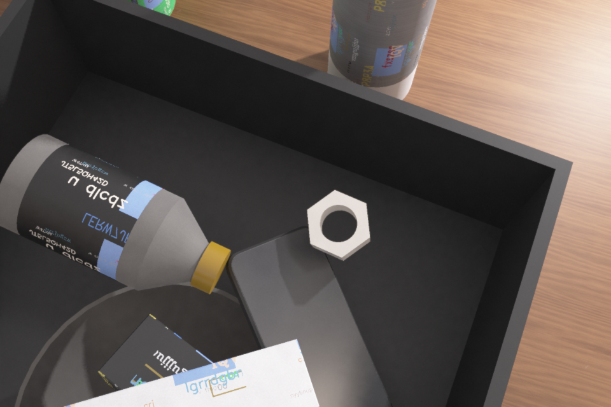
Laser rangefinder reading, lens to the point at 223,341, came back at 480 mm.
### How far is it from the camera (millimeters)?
480 mm

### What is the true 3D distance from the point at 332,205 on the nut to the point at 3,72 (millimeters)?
258 mm

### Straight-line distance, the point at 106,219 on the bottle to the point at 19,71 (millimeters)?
185 mm

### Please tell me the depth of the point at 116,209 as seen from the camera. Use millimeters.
380 mm

